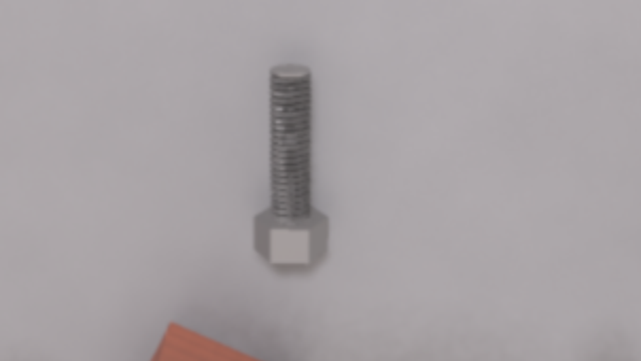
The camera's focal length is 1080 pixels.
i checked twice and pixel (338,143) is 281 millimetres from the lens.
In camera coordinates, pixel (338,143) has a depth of 281 millimetres.
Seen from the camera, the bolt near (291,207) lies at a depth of 274 millimetres.
